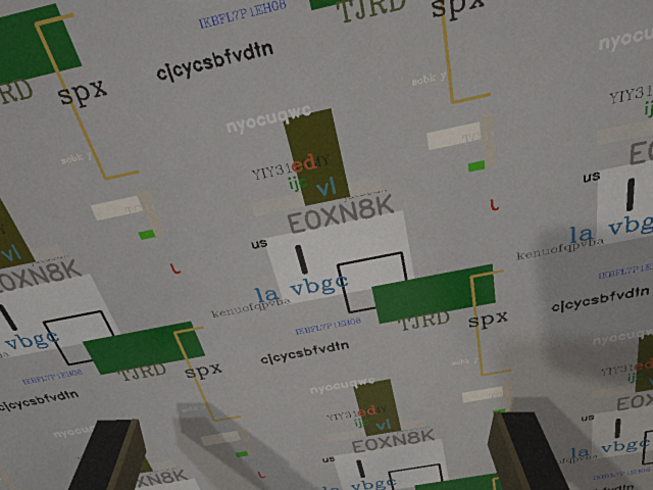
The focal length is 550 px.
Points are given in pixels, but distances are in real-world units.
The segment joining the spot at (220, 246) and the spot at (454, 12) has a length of 60 mm.
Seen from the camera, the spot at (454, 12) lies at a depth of 89 mm.
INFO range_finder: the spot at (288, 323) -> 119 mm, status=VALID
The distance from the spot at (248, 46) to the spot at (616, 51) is 61 mm.
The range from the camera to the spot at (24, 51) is 91 mm.
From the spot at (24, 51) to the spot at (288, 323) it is 70 mm.
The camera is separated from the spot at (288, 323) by 119 mm.
